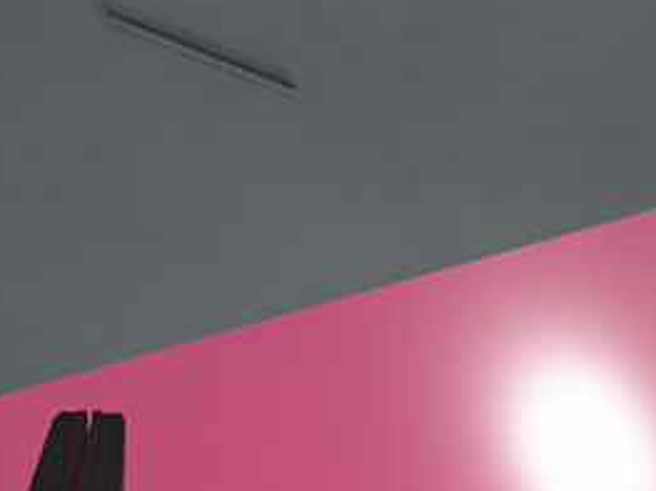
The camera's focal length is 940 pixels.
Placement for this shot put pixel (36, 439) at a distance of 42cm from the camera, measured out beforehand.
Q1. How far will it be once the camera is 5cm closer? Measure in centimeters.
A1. 37cm.

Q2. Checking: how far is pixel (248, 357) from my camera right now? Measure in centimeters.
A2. 40.2cm.

